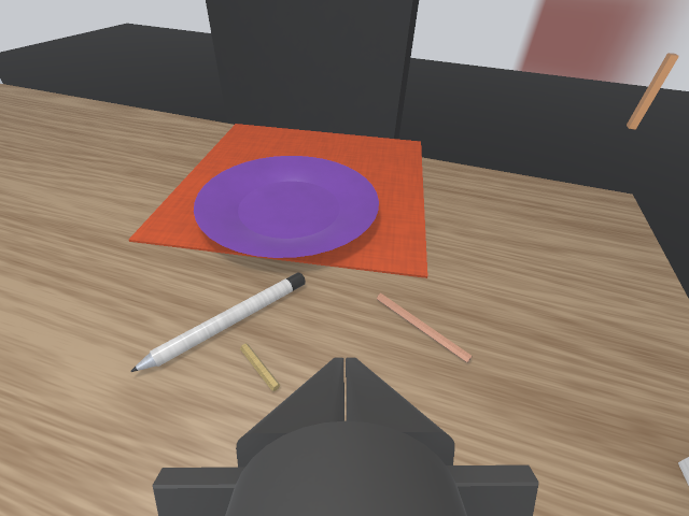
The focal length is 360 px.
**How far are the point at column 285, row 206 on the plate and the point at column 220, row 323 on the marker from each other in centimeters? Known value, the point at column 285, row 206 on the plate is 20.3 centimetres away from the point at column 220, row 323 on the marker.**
20.3 centimetres.

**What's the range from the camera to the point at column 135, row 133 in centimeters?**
65.5 centimetres.

